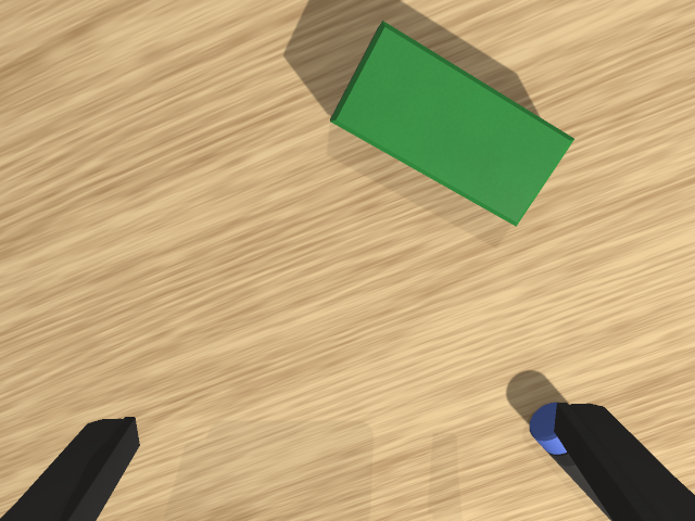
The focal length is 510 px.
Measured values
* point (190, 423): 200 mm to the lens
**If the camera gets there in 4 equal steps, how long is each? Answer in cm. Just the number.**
5

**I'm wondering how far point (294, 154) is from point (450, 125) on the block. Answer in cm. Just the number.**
5.2

